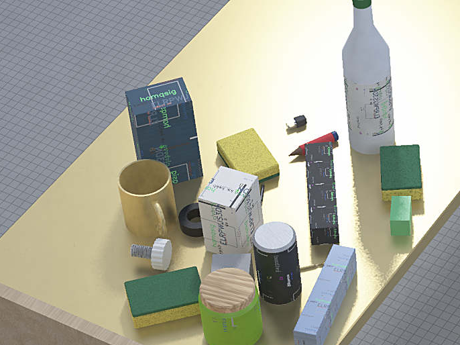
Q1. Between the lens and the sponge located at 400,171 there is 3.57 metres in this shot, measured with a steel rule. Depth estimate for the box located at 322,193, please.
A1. That's 3.54 metres.

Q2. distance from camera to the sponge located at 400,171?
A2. The camera is 3.57 metres from the sponge located at 400,171.

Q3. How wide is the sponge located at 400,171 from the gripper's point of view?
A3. 0.06 metres wide.

